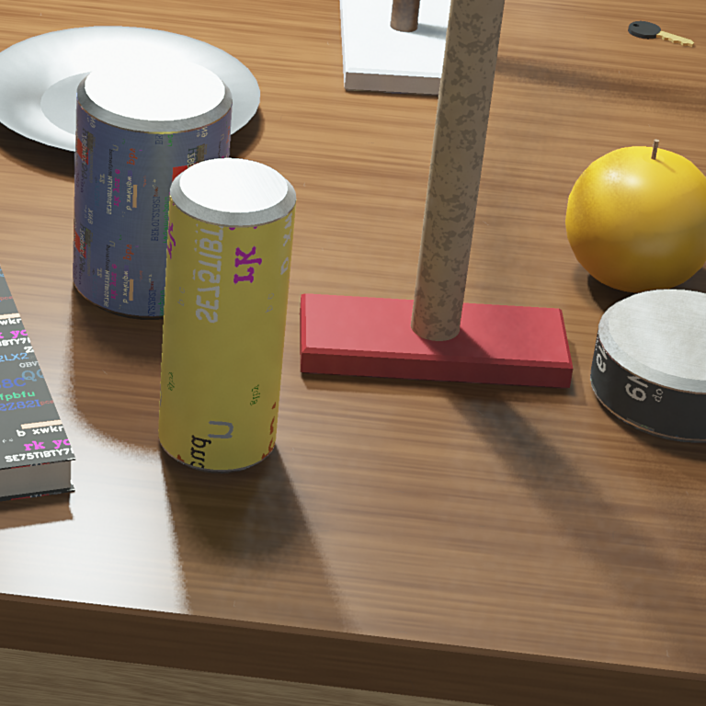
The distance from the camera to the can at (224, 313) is 93.1 centimetres.
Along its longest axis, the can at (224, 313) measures 14 centimetres.
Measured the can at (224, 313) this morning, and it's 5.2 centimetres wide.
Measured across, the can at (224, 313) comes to 5.2 centimetres.
